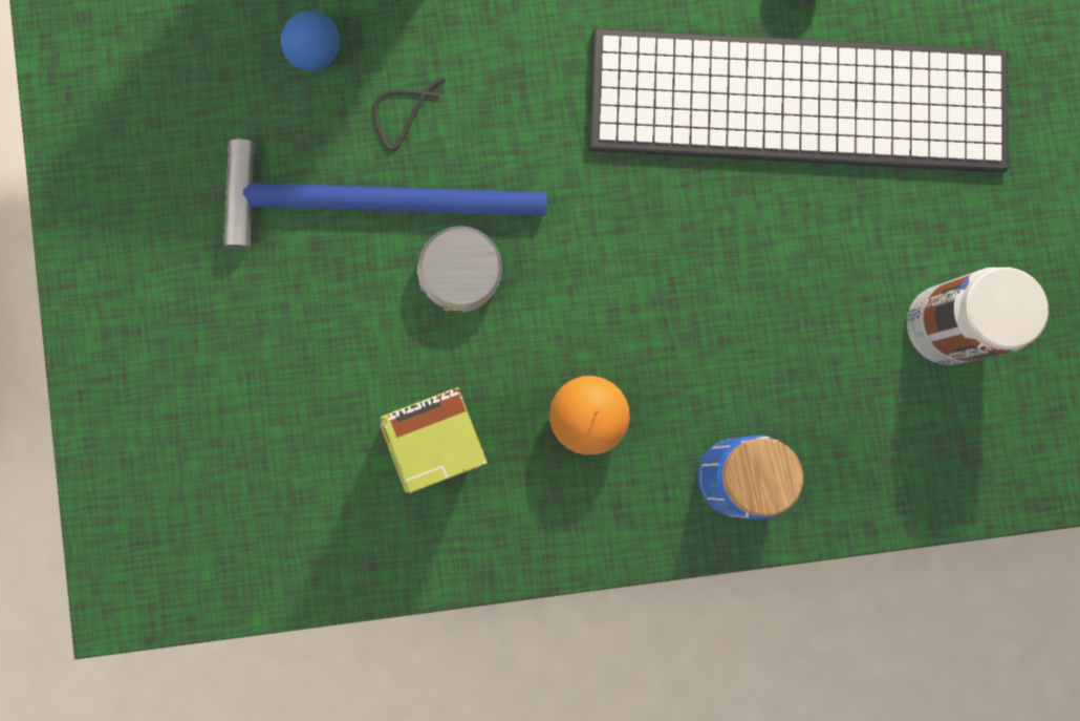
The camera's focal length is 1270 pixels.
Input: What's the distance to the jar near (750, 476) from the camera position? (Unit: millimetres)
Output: 1187
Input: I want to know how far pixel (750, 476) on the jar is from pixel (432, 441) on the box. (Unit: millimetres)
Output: 320
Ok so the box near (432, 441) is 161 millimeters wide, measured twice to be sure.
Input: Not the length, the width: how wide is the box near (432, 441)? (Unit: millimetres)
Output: 161
